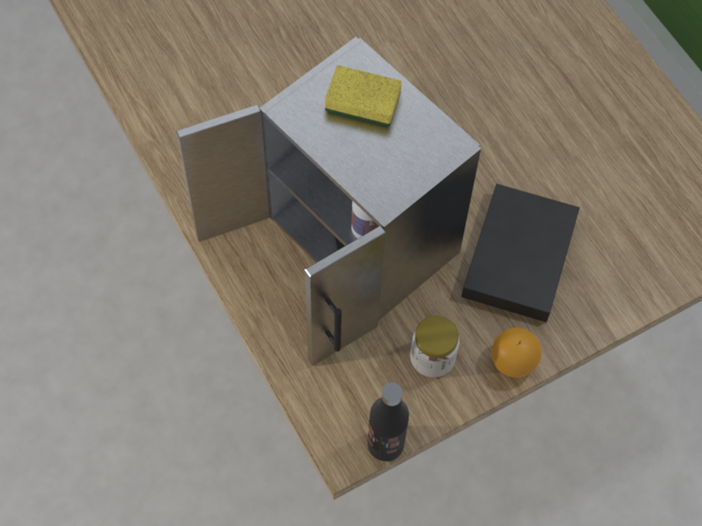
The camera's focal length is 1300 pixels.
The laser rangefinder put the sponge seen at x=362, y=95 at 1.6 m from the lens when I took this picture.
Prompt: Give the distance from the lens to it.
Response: From what you told me, 1.6 m.

